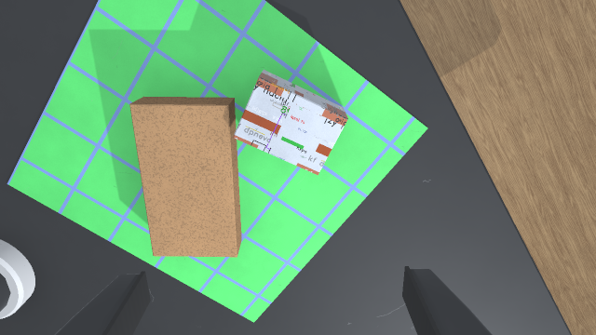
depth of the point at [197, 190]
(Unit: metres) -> Estimated at 0.322m.
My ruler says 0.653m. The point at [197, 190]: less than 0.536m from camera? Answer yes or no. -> no
